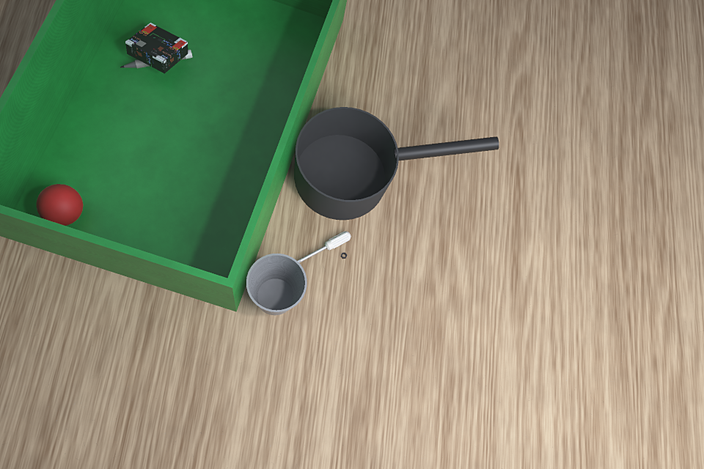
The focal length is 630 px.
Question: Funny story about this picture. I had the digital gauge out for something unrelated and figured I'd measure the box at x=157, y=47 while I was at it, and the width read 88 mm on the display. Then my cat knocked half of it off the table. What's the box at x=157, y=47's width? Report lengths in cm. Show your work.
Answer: Physical size = 8.8 cm (your figure)
Answer: 8.8 cm
